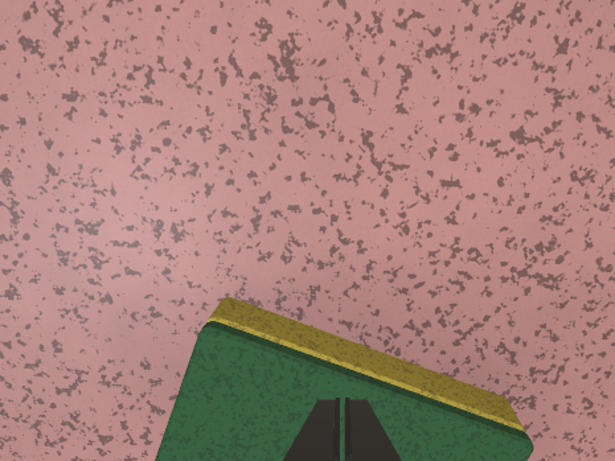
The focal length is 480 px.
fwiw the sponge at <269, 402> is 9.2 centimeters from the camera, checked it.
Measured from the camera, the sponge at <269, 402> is 9.2 centimeters away.
